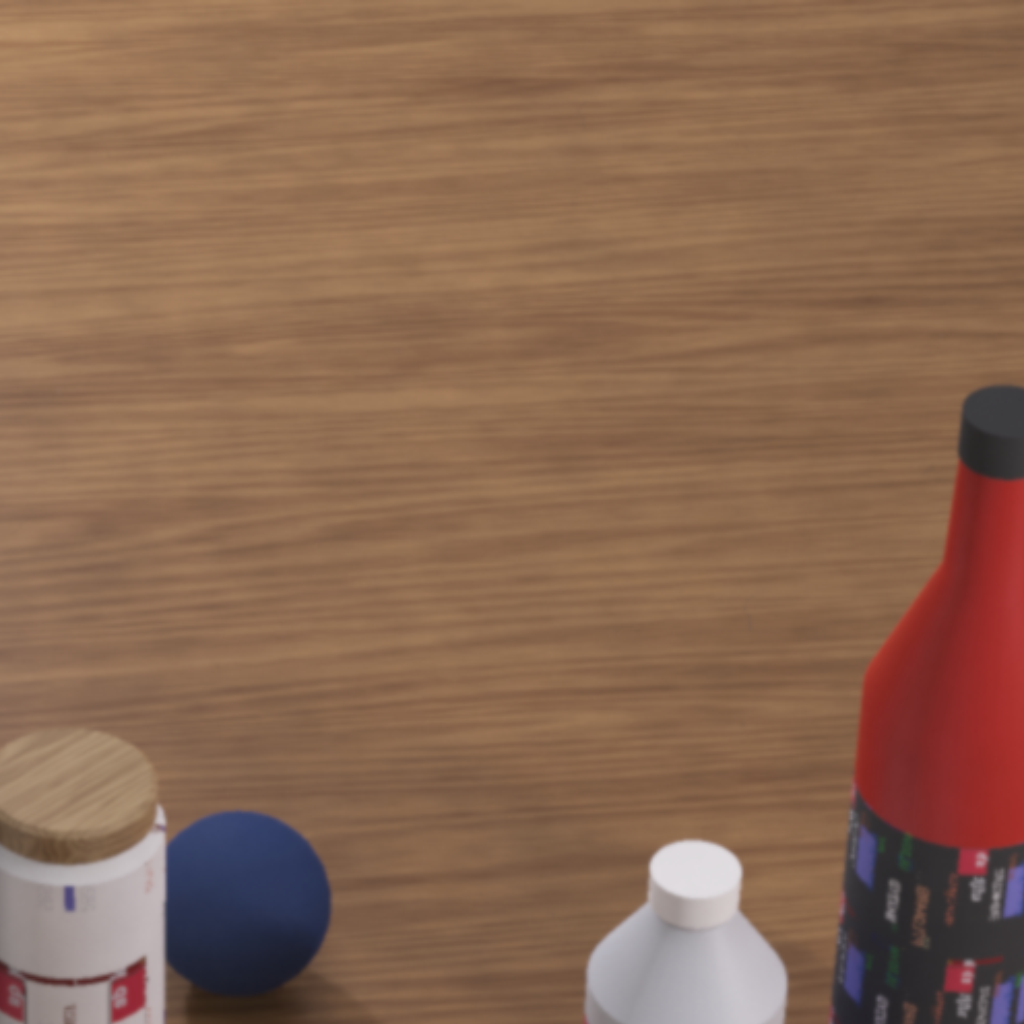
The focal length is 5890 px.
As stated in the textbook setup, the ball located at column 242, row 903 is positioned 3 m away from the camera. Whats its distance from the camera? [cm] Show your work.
Depth: about 300.0 cm (your figure)
Answer: 300.0 cm
